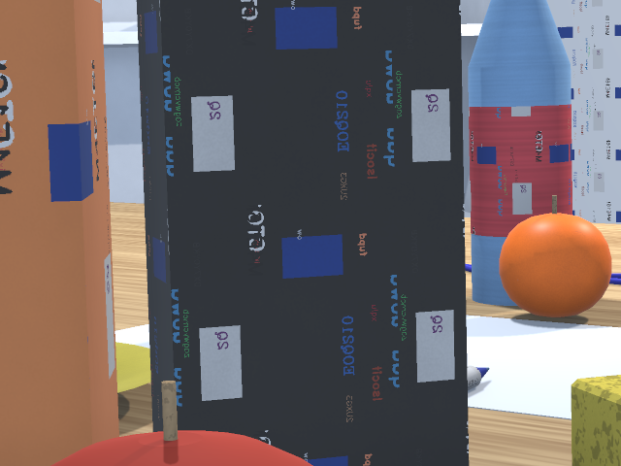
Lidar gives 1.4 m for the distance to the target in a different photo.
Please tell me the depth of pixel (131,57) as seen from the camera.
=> 2.098 m
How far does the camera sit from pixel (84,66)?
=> 0.486 m
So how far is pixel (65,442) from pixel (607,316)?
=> 0.463 m
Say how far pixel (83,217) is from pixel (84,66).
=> 0.049 m
